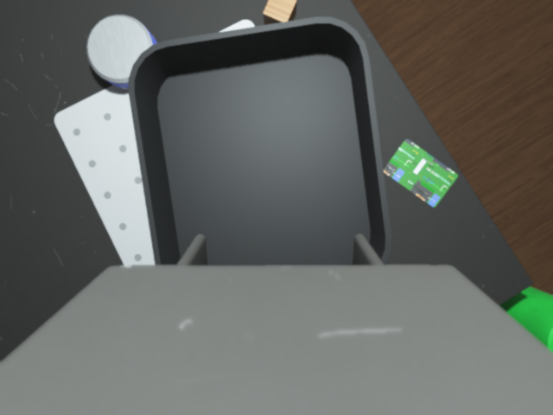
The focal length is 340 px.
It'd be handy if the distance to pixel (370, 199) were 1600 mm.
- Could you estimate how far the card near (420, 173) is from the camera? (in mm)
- I'd say 458 mm.
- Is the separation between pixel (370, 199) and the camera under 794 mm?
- Yes
